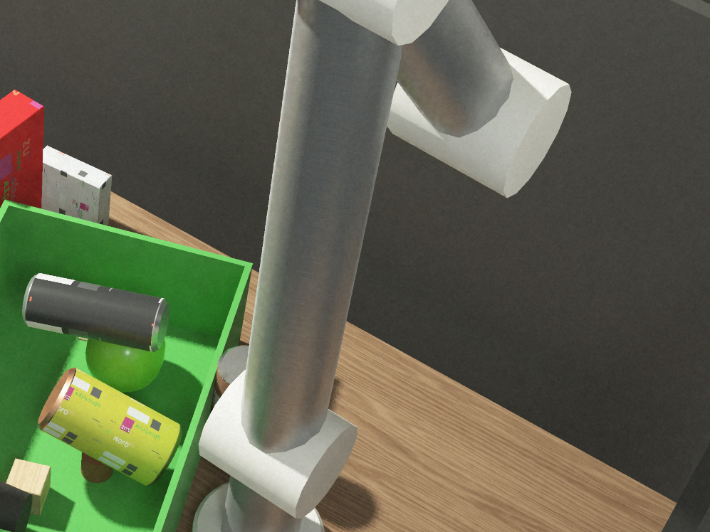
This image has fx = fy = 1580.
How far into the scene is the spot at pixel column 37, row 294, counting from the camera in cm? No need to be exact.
151 cm

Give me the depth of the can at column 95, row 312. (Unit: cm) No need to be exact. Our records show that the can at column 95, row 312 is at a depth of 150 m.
I think there's been a mix-up: it looks like 150 cm, not 150 m.

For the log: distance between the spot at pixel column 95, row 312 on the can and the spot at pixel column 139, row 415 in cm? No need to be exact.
11 cm

